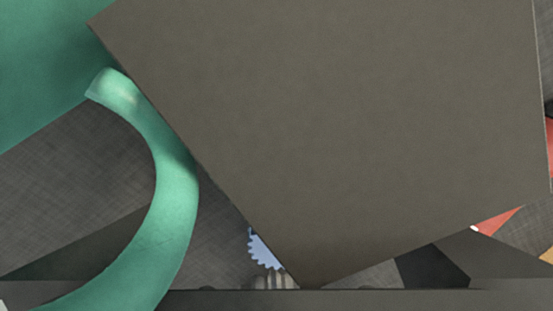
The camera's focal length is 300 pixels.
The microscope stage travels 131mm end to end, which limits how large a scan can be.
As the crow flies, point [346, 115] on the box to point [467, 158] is 29mm.
